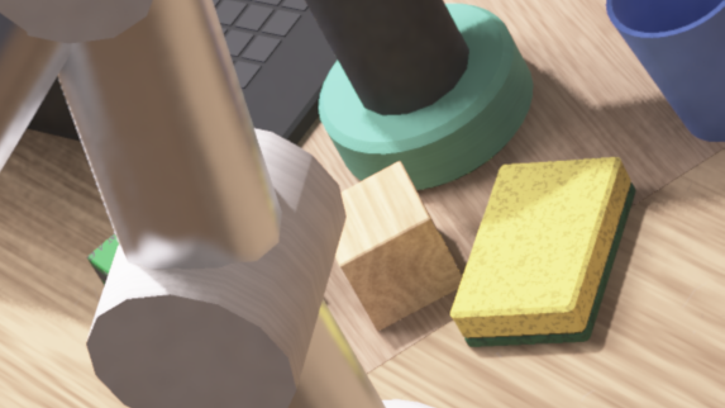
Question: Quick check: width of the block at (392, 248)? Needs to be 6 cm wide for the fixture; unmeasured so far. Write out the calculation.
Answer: Distance ≈ 204.1 cm
Opposite edges: (343, 270), (433, 222)
Size in pixels = √((433 - 343)² + (270 - 222)²) = 102 px
Focal length ≈ 4320 px
Real size = distance × size in pixels / focal length = 204.1 × 102 / 4320 = 4.8 cm
